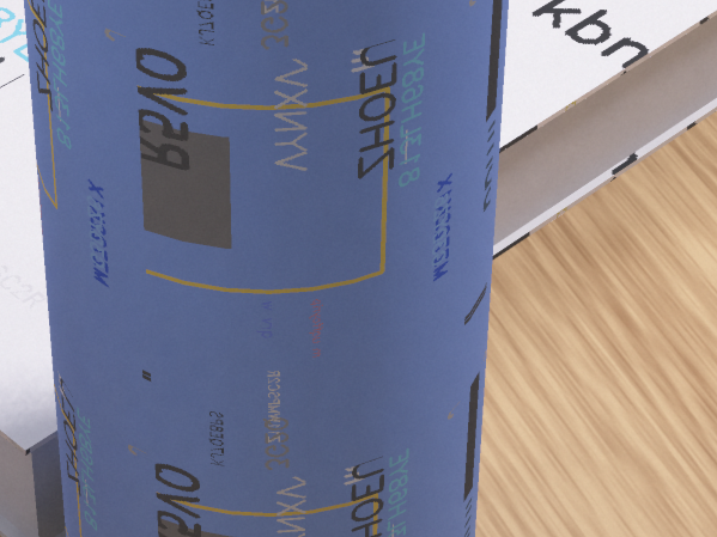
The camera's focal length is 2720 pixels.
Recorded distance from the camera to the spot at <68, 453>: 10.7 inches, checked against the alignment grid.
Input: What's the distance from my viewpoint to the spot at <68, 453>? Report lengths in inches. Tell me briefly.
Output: Based on your figure, 10.7 inches.
